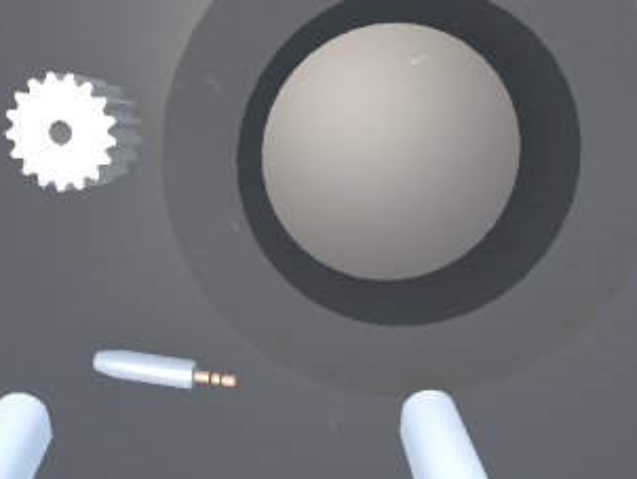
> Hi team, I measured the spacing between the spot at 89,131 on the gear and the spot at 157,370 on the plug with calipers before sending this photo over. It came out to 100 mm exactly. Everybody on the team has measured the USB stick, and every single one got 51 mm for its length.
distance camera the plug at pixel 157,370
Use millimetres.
252
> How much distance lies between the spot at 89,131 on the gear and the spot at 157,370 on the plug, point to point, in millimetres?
100
